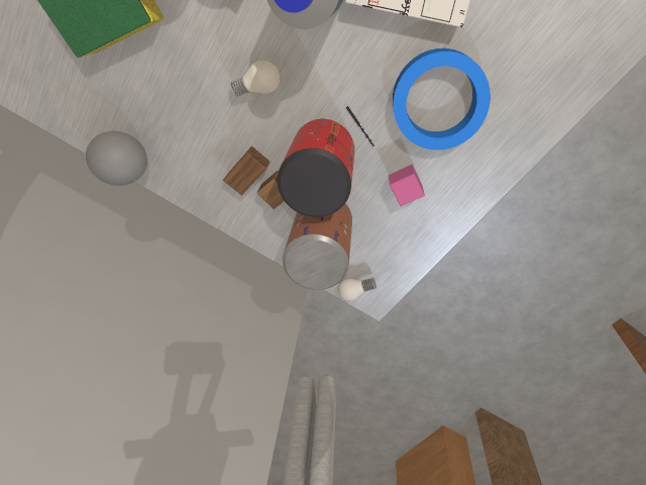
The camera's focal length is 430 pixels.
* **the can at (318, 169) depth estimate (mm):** 417
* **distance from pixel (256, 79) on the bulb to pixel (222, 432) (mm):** 590
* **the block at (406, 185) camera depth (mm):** 499
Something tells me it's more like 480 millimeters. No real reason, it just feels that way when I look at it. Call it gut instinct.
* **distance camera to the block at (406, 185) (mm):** 499
